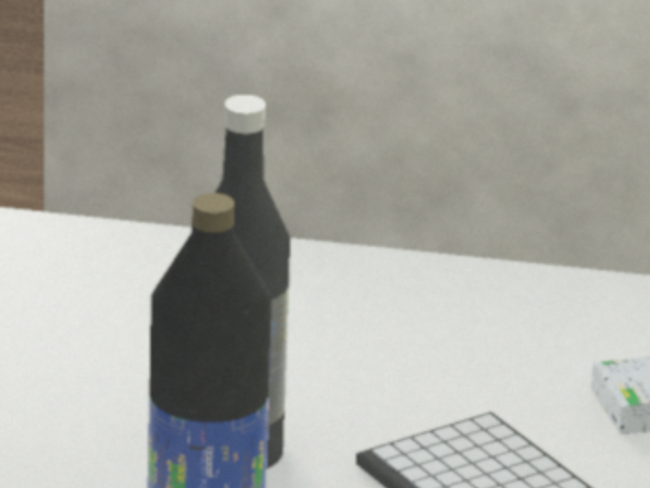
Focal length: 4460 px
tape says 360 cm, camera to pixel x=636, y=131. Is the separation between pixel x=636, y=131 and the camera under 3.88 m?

yes

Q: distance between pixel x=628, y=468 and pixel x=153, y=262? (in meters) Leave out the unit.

0.45

